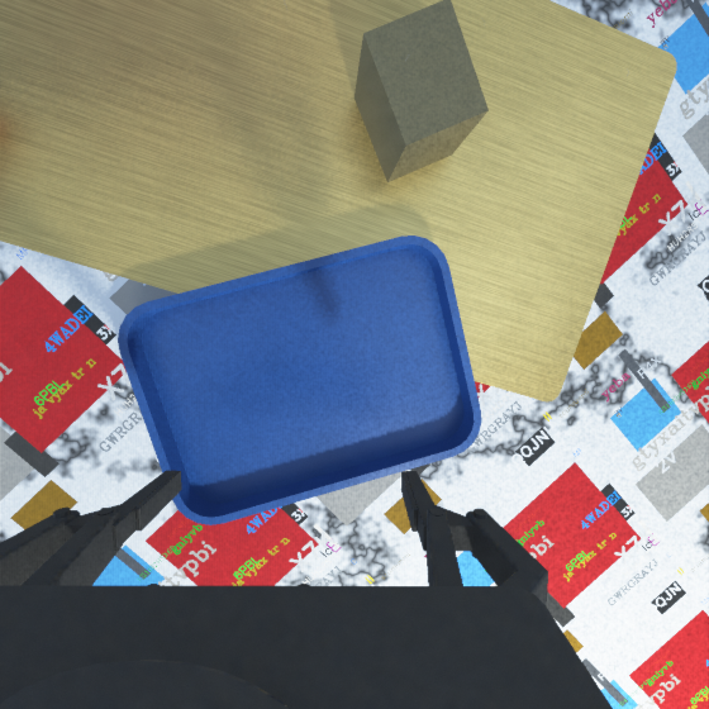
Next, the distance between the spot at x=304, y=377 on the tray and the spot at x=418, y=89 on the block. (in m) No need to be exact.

0.16 m

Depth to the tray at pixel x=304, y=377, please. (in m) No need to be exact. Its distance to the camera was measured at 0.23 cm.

Roughly 0.23 m. The 0.23 cm figure must have the wrong number or unit.

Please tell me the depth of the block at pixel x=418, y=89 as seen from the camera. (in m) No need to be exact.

0.17 m

